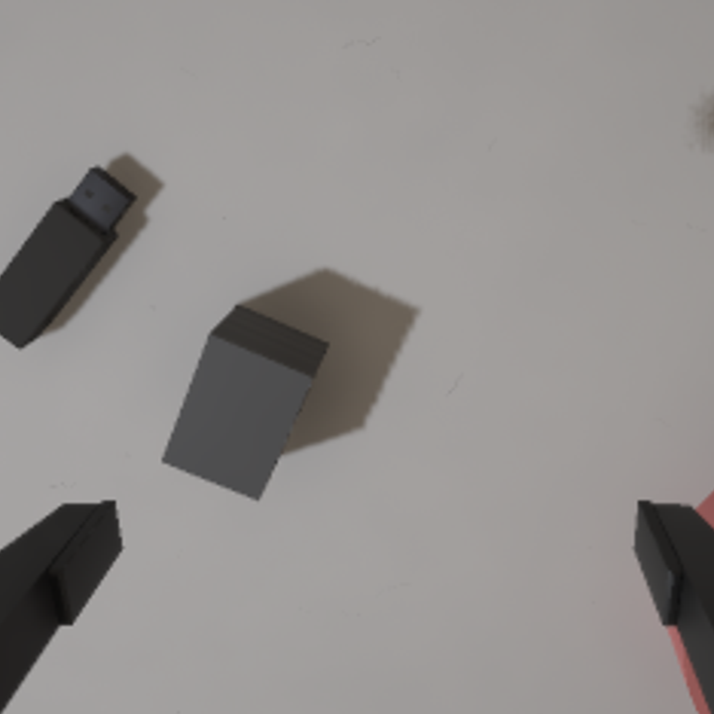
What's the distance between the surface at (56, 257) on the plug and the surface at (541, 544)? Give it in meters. around 0.154 m
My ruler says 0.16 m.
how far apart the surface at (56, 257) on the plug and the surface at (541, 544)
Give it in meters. 0.16 m
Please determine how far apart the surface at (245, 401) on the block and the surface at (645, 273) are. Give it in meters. around 0.11 m
